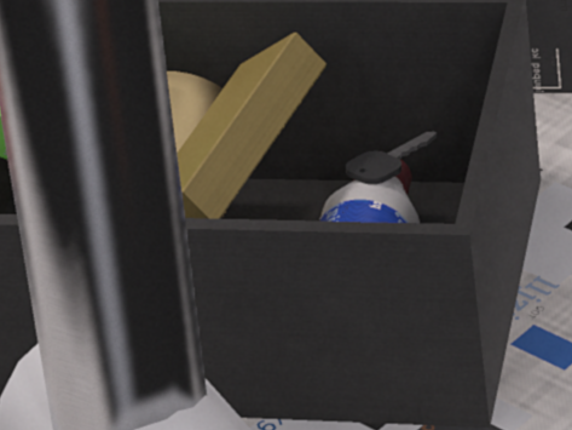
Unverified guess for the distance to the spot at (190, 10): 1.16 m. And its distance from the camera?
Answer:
1.59 m
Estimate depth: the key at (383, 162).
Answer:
1.56 m
